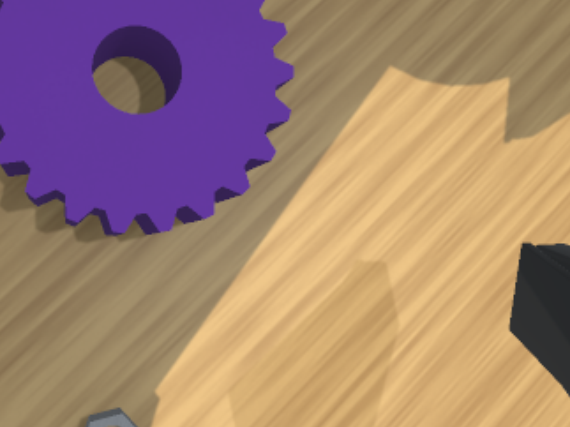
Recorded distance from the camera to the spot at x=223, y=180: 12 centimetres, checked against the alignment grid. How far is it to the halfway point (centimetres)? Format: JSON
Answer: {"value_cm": 6}
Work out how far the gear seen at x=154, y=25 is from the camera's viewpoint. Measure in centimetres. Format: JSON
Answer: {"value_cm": 11.8}
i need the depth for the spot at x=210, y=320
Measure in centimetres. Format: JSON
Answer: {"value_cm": 13.7}
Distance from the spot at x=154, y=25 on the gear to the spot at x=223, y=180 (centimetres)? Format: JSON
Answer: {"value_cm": 3}
